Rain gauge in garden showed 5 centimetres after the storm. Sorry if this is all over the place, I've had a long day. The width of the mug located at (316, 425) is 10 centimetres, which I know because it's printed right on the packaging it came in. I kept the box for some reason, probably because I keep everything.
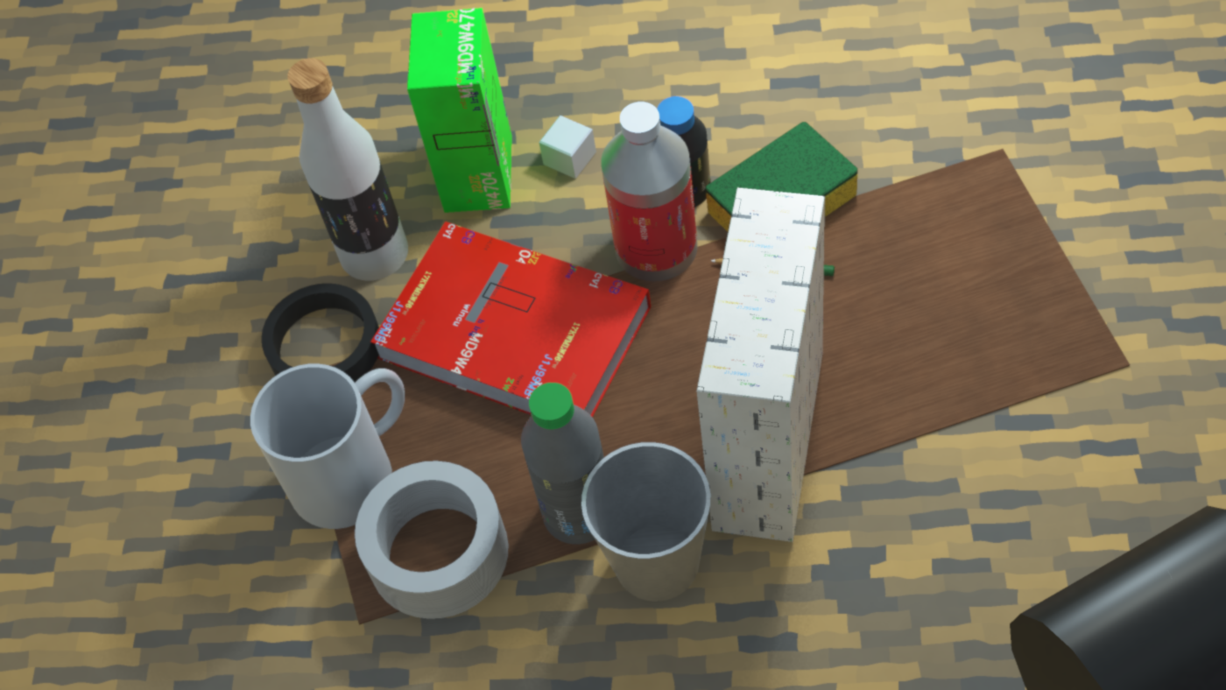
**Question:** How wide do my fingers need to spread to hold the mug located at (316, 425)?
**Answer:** 10 centimetres

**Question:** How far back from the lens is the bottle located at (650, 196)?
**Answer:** 137 centimetres

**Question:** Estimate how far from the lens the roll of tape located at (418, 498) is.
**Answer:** 136 centimetres

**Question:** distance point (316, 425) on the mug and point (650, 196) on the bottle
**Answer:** 33 centimetres

